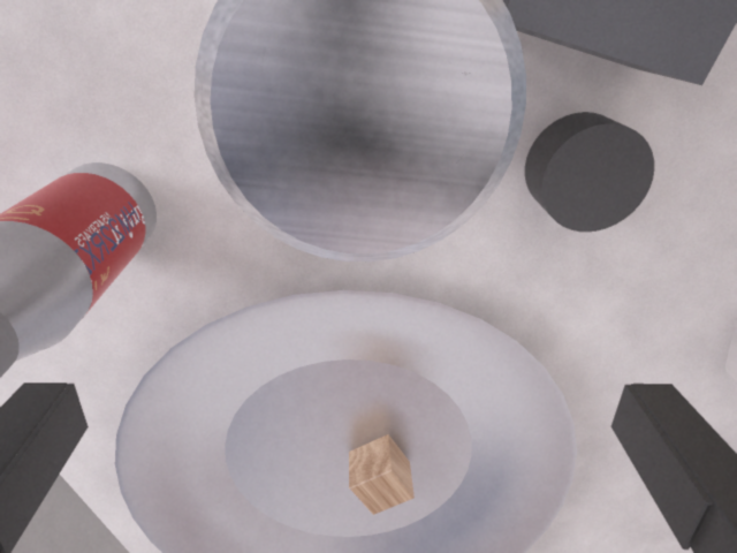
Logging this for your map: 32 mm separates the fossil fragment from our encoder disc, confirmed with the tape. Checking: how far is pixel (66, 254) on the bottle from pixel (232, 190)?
92 mm.
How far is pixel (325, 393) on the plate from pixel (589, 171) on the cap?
173 mm.
